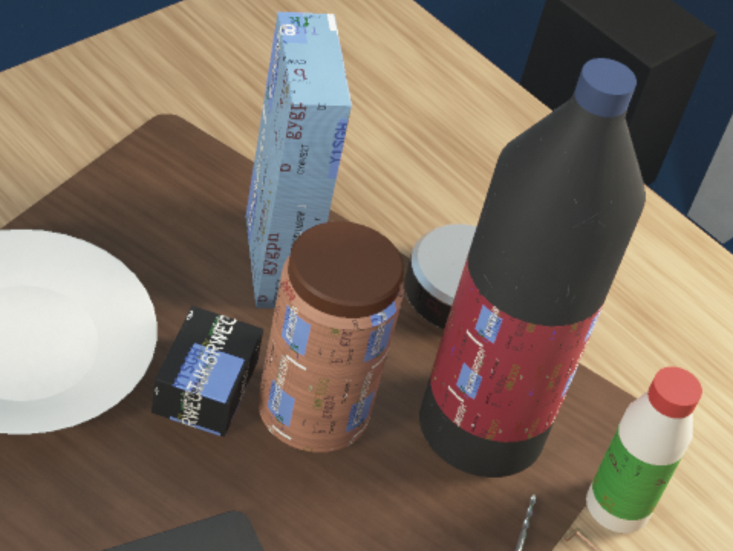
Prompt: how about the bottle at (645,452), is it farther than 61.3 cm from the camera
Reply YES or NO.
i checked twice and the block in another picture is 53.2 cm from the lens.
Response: YES

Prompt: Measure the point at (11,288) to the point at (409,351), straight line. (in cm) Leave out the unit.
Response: 28.1

